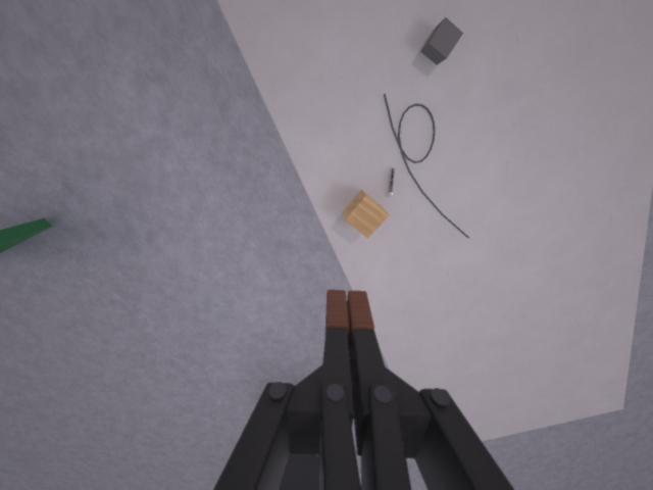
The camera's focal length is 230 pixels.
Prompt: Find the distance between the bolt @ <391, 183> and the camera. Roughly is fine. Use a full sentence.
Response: The range from the camera to the bolt @ <391, 183> is 15 in.

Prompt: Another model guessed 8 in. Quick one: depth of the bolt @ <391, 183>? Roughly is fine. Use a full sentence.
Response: The bolt @ <391, 183> is at a depth of 15 in.

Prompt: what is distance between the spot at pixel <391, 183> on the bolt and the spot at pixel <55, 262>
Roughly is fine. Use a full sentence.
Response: The segment joining the spot at pixel <391, 183> on the bolt and the spot at pixel <55, 262> has a length of 67 in.

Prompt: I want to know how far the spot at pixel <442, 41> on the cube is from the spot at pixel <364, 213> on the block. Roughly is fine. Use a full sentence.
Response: In the real scene, the spot at pixel <442, 41> on the cube and the spot at pixel <364, 213> on the block are separated by 9 in, point to point.

